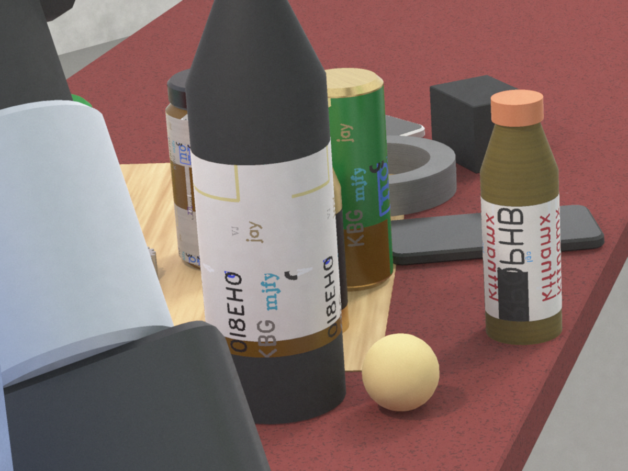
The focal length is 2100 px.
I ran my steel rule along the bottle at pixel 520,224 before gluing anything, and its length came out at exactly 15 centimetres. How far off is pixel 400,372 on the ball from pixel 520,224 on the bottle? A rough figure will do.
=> about 13 centimetres
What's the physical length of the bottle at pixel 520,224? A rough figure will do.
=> 15 centimetres
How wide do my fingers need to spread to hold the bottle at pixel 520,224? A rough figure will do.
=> about 5 centimetres
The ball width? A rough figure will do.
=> about 4 centimetres
